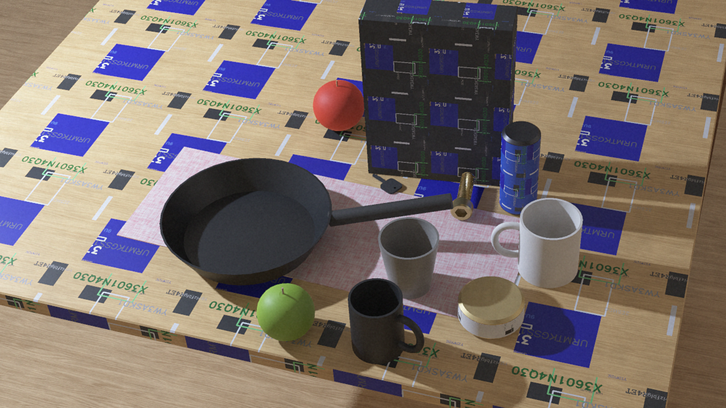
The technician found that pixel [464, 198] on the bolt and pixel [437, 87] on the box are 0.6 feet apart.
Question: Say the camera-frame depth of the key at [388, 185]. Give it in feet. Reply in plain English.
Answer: That's 6.3 feet.

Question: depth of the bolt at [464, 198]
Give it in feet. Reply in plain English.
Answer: The camera is 6 feet from the bolt at [464, 198].

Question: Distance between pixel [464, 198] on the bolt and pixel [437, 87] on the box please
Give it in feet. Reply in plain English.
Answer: The answer is 0.6 feet.

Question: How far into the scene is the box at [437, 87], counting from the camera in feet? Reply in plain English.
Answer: 5.9 feet.

